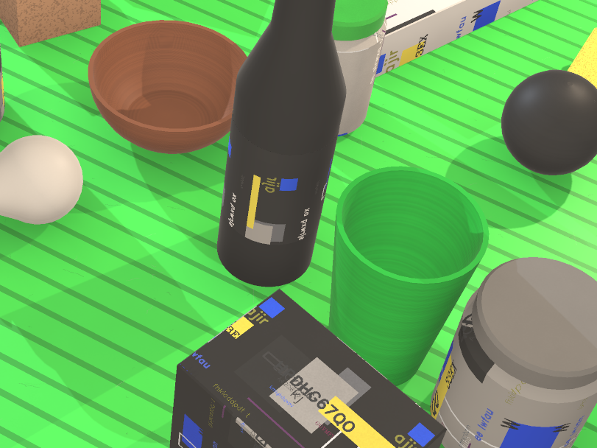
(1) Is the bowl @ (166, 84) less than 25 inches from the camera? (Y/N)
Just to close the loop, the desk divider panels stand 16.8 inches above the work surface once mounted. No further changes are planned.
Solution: N
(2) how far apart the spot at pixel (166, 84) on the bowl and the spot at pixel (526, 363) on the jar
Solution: 14 inches
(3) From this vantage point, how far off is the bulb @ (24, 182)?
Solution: 27.5 inches
